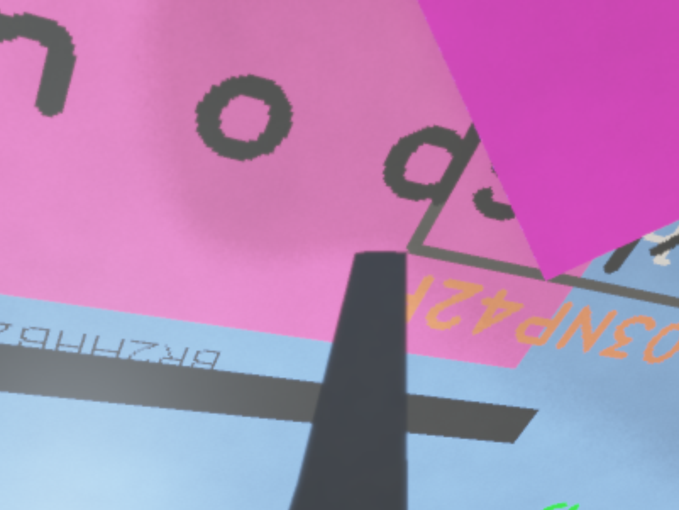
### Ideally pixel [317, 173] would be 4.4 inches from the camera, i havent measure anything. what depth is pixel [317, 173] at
6.7 inches.

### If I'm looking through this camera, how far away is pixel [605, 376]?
Its depth is about 9.1 inches.

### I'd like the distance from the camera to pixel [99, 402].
Close to 8.1 inches.

